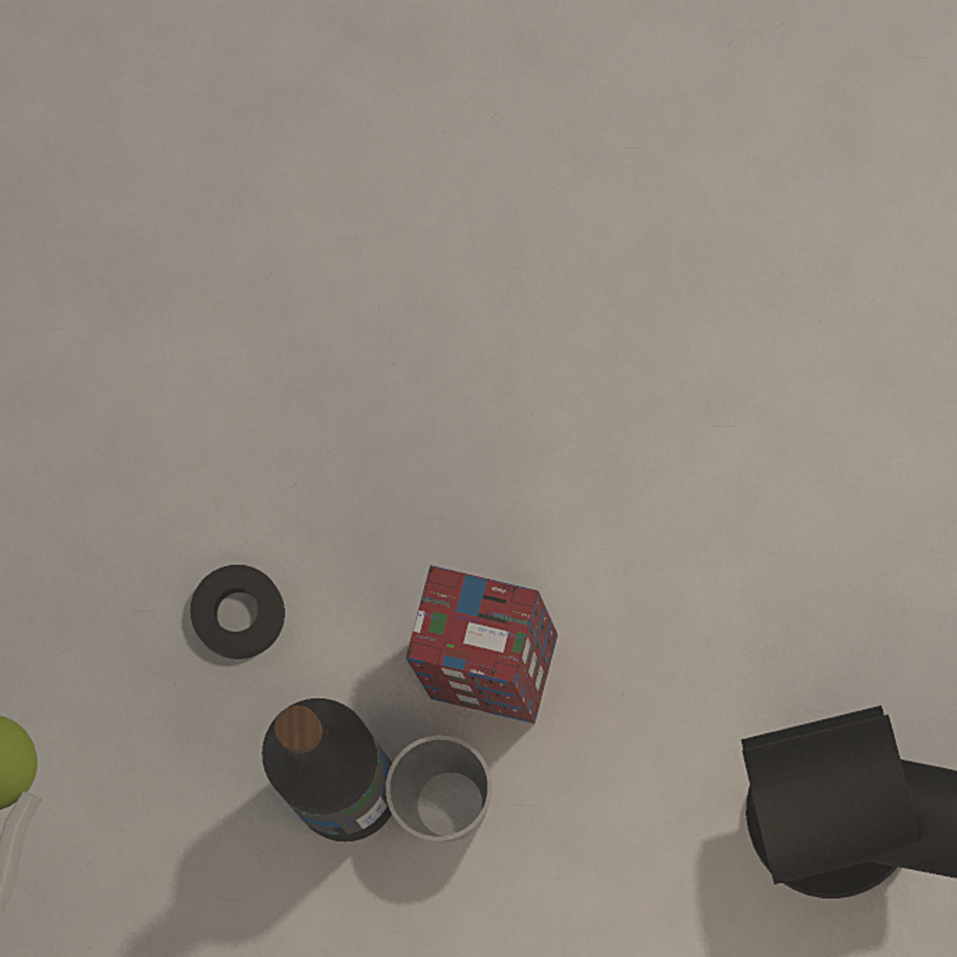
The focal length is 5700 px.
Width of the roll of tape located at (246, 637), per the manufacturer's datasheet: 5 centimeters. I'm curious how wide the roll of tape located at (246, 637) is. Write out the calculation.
Physical size ≈ 5.0 cm (as stated)
So the width is 5.0 cm.
